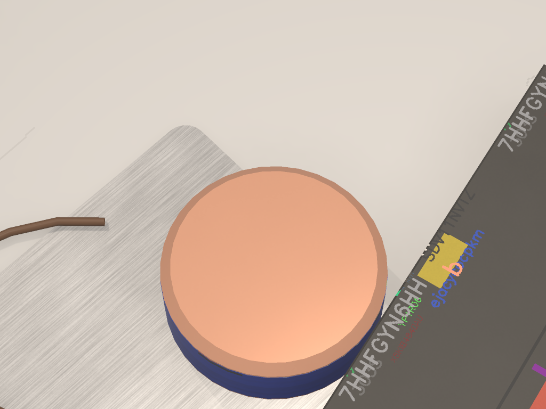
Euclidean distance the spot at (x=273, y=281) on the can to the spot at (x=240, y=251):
0.7 in.
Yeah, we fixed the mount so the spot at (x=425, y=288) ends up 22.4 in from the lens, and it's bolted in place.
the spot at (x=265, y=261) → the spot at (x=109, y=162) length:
3.7 in.
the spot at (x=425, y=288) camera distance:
22.4 in.
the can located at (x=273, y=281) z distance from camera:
22.3 in.
